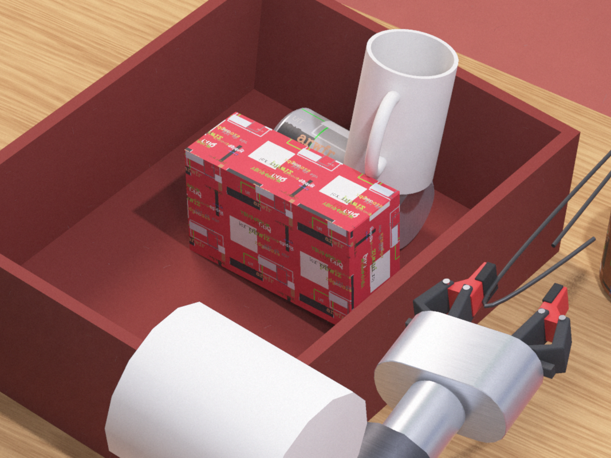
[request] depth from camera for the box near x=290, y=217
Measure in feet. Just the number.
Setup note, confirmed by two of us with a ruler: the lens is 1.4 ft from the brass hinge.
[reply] 8
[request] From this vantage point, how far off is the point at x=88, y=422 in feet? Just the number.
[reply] 8
